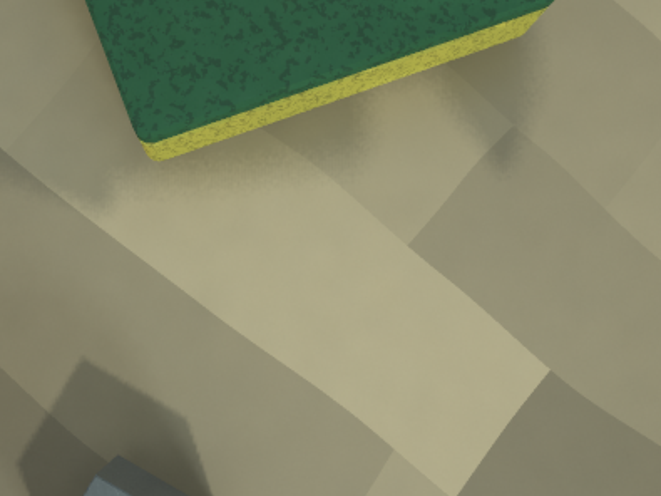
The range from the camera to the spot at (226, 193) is 19.6 centimetres.
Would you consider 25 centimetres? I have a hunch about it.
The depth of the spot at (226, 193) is 19.6 centimetres.
